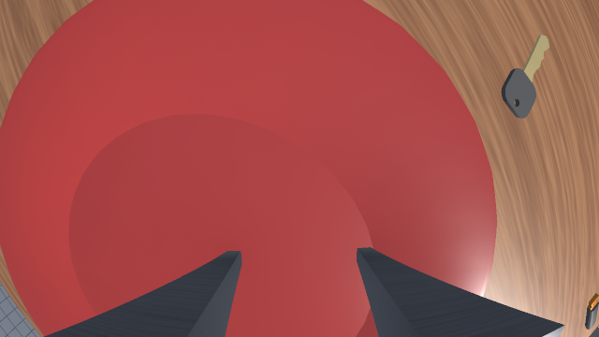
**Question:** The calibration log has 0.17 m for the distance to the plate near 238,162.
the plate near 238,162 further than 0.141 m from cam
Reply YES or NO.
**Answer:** YES.

